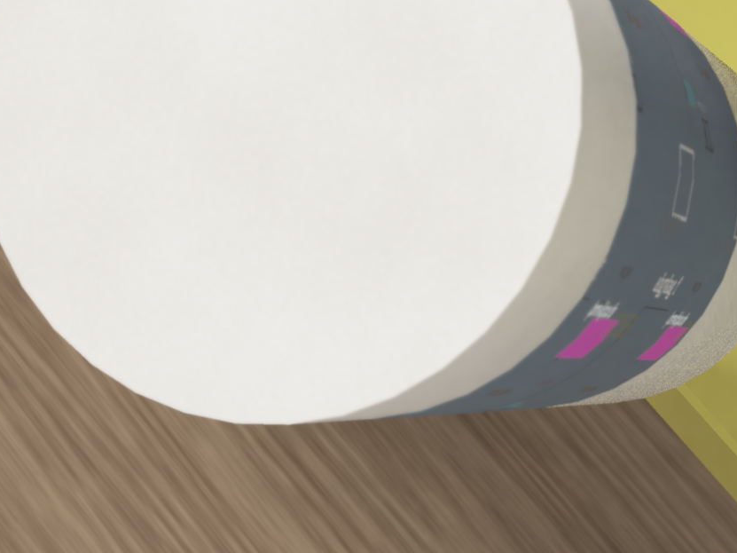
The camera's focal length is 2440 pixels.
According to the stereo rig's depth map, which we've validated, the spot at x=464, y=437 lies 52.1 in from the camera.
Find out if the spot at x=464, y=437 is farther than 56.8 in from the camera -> No
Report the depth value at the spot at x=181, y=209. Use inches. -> 11.4
